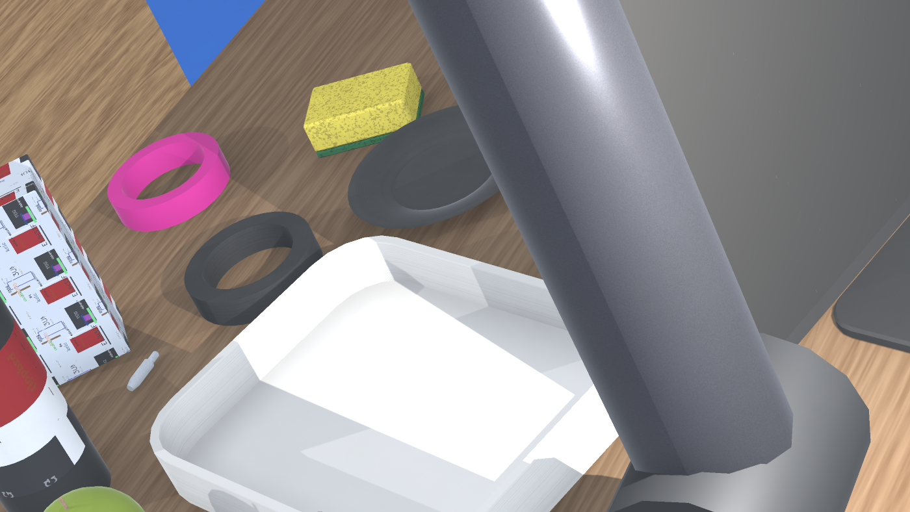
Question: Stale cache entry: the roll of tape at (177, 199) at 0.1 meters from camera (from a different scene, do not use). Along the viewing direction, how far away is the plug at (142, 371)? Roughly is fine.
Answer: 1.7 meters.

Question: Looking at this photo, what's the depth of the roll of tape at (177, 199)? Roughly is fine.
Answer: 1.8 meters.

